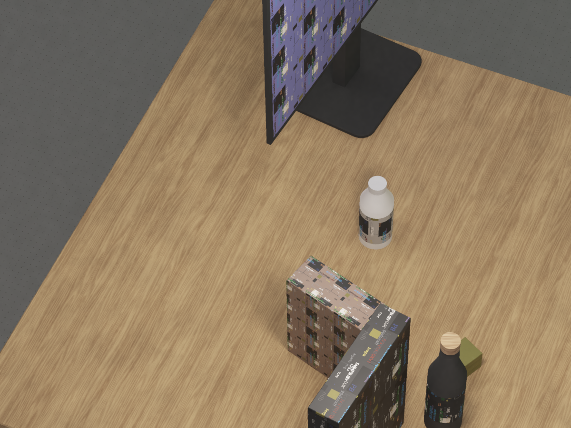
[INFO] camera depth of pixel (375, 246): 3.42 m
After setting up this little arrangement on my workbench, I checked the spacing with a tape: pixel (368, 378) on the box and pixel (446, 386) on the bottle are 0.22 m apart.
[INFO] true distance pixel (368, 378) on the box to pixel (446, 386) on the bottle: 0.22 m
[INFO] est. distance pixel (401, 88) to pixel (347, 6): 0.26 m
